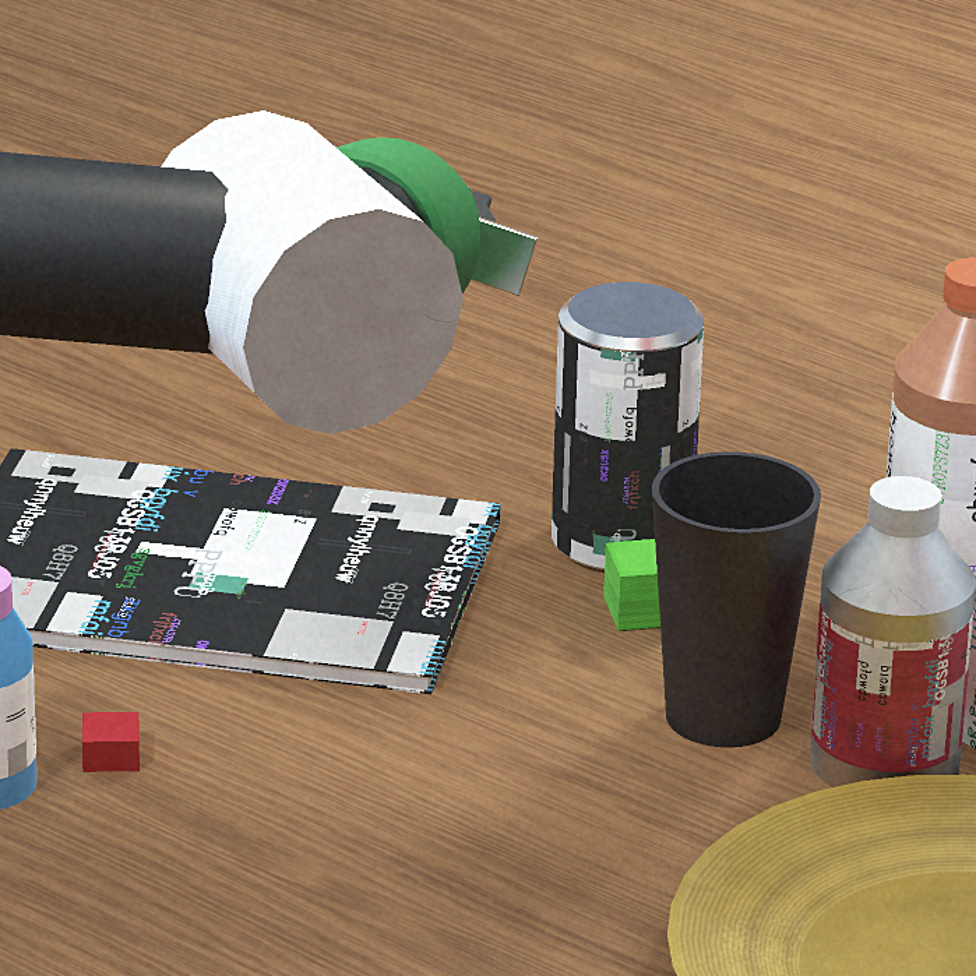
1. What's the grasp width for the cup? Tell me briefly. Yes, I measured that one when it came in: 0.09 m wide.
0.09 m
